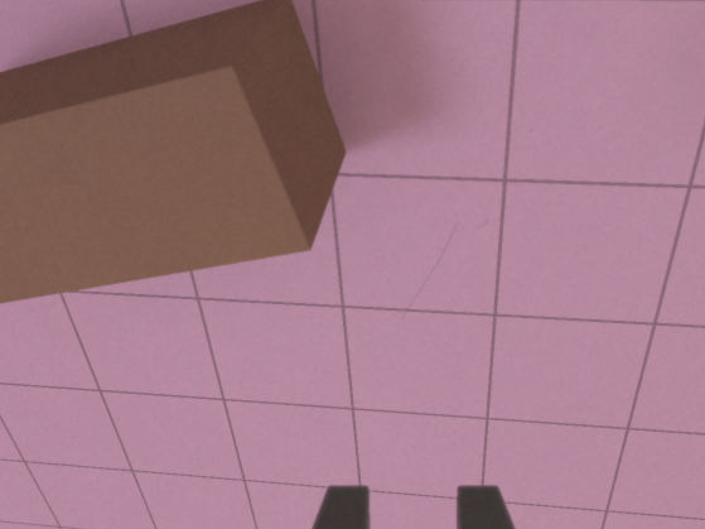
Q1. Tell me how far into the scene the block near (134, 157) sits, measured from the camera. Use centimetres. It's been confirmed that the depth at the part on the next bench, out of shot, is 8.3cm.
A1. 14.6cm

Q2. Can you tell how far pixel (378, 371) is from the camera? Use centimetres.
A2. 23.4cm

